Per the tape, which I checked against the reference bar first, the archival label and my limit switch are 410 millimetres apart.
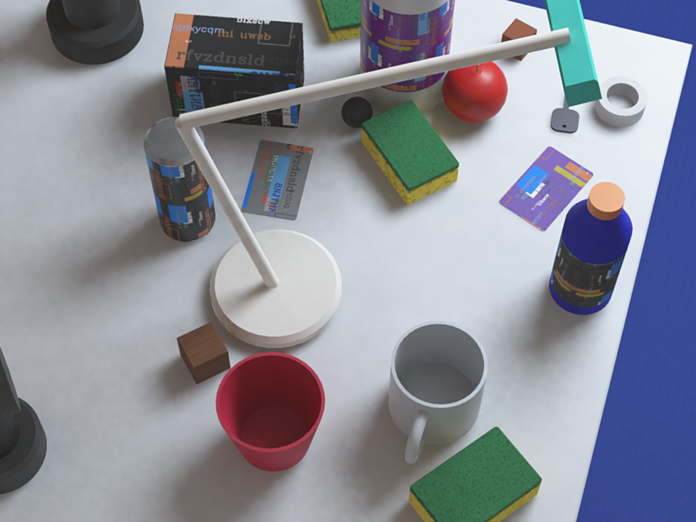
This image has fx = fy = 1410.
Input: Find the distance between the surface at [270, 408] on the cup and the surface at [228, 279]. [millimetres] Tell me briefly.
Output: My estimate is 131 millimetres.
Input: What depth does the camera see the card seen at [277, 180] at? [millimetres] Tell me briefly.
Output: Around 1368 millimetres.
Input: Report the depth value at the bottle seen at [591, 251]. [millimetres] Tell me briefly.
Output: I'd estimate 1202 millimetres.
